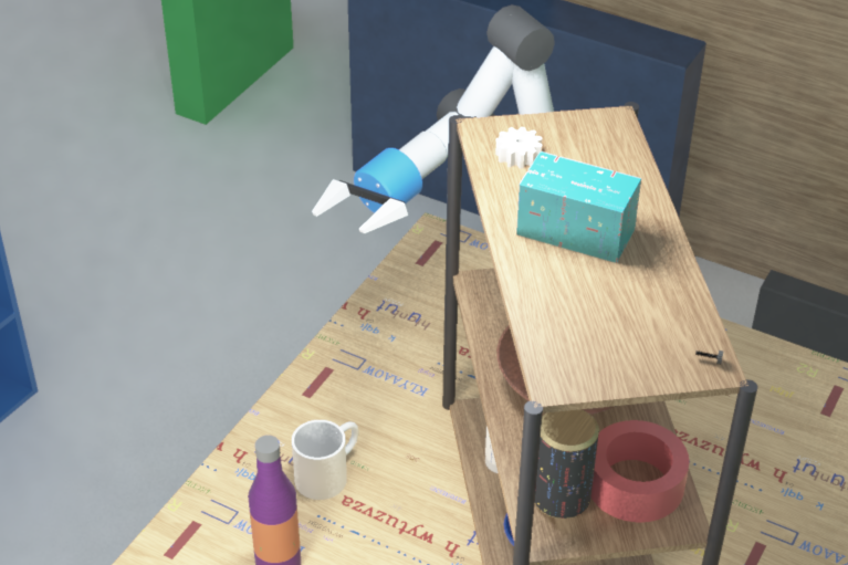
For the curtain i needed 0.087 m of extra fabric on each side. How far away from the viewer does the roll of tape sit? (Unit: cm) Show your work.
Physical size ≈ 10.2 cm
Endpoints: (594, 465), (686, 477)
Apparent size = √((686 - 594)² + (477 - 465)²) = 93 px
Focal length ≈ 1520 px
Distance = focal length × physical size / apparent size = 1520 × 10.2 / 93 = 166.7 cm
